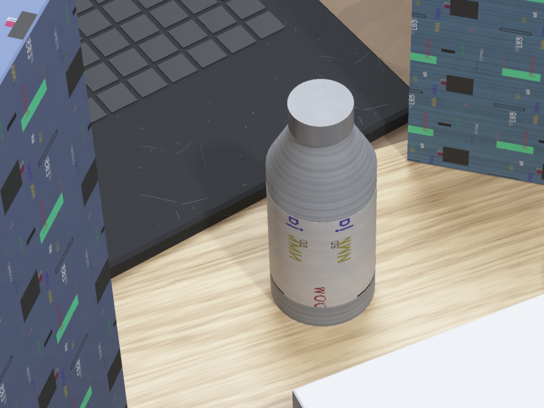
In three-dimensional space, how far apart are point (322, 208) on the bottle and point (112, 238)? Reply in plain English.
The 3D distance between point (322, 208) on the bottle and point (112, 238) comes to 138 millimeters.
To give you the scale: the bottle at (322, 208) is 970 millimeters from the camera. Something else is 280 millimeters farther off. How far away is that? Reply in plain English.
Going by the figure you gave, it's 1250 millimeters.
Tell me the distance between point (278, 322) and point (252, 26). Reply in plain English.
The distance from point (278, 322) to point (252, 26) is 197 millimeters.
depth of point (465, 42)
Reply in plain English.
The depth of point (465, 42) is 1032 millimeters.
